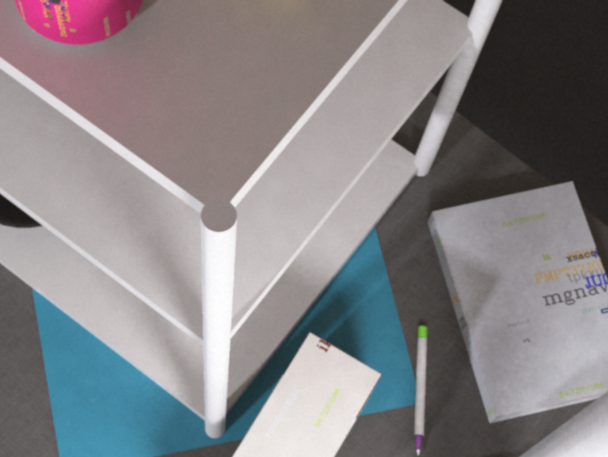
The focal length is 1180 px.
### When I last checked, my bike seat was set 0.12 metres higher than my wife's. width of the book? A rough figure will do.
0.14 metres

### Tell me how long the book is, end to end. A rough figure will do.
0.19 metres

